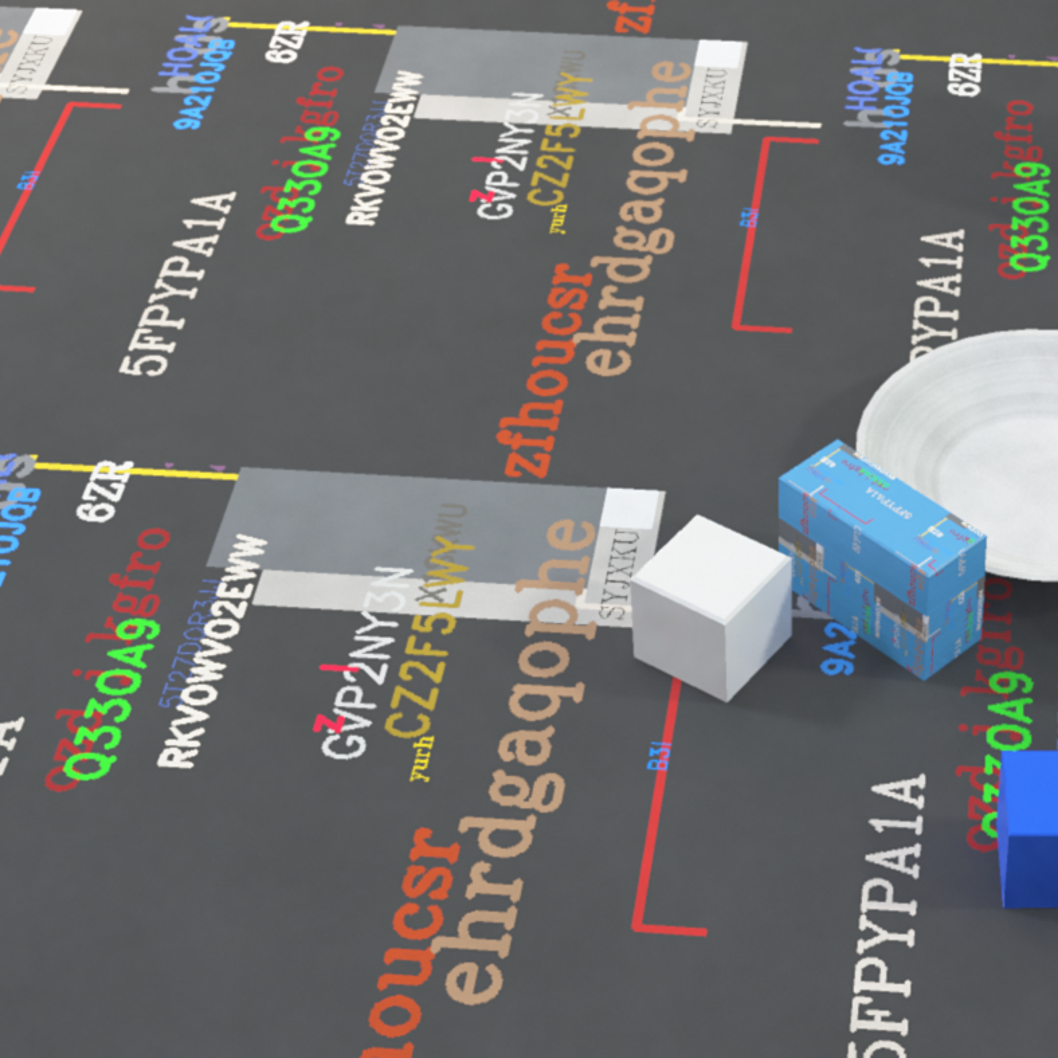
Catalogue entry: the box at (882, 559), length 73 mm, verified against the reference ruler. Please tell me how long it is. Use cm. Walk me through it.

Actual span = 7.3 cm (given)
There's nothing to calculate: the length is 7.3 cm.
